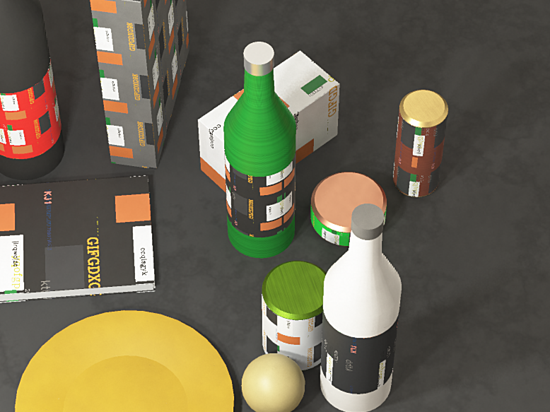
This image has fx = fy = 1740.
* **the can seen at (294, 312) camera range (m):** 1.78
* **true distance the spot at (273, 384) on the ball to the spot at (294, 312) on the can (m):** 0.08
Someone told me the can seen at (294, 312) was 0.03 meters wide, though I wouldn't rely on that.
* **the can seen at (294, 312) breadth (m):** 0.06
